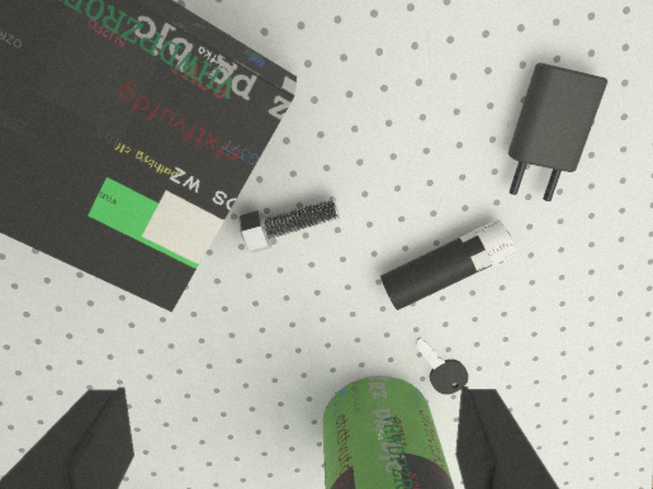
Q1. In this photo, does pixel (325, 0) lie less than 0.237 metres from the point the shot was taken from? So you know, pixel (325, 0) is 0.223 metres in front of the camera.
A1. Yes.

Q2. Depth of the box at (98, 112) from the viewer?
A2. 0.179 metres.

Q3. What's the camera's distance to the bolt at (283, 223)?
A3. 0.245 metres.

